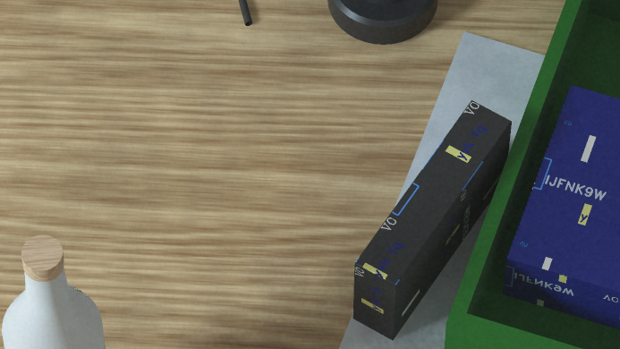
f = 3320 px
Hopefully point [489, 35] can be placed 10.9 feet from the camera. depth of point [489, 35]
9.4 feet
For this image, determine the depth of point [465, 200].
8.9 feet
